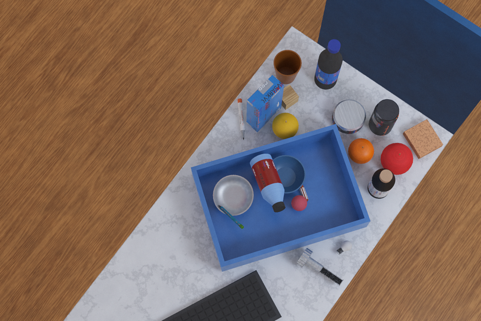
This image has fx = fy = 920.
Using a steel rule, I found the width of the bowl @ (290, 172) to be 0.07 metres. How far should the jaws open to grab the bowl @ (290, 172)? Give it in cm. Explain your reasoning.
Physical size: about 7.0 cm (as stated)
There's nothing to calculate: the width is 7.0 cm.
